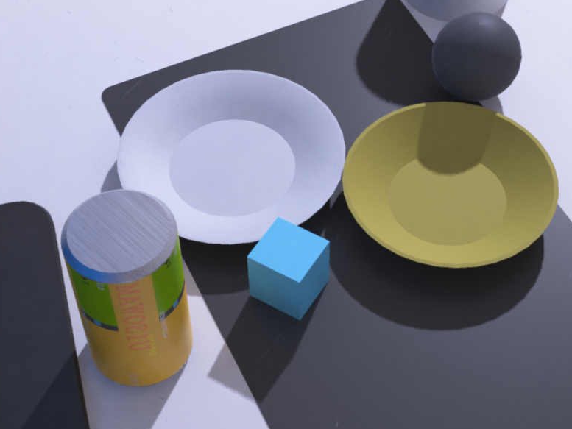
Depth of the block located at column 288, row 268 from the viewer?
75.8 cm
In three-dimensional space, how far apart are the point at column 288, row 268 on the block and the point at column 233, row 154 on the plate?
13.9 cm
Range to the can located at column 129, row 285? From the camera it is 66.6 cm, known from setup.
66.6 cm
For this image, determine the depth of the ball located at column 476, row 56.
85.1 cm
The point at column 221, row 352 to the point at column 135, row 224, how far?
12.9 cm
